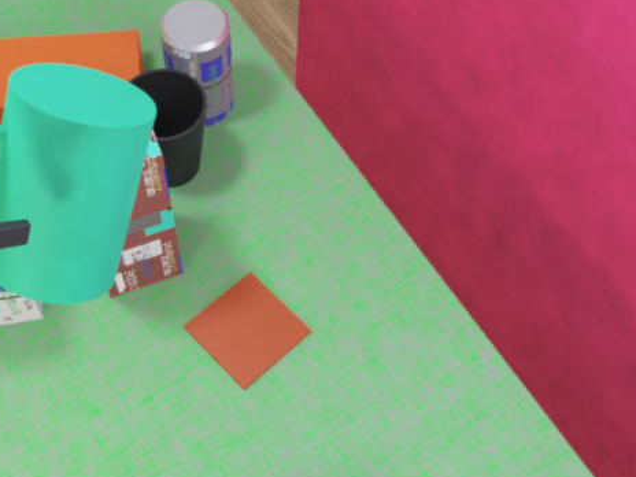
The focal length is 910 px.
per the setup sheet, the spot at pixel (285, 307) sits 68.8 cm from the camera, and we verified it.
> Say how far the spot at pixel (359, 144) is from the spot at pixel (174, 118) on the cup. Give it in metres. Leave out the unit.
0.48
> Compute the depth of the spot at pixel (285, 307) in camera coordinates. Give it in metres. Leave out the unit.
0.688
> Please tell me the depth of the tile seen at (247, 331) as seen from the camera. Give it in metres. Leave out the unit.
0.677
